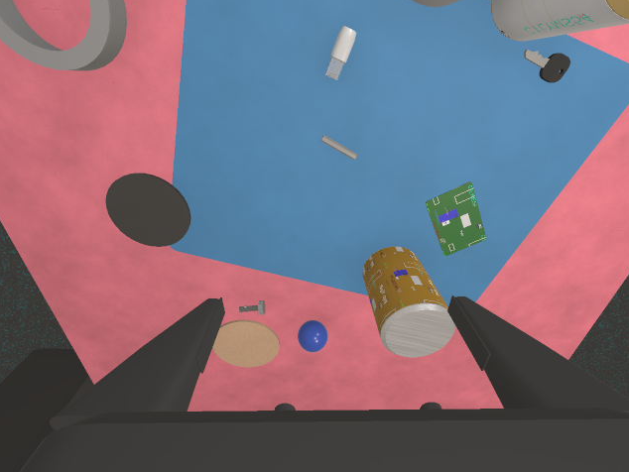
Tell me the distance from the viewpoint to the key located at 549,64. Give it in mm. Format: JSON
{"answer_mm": 259}
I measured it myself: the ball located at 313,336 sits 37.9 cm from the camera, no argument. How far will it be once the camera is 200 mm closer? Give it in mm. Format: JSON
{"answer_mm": 179}
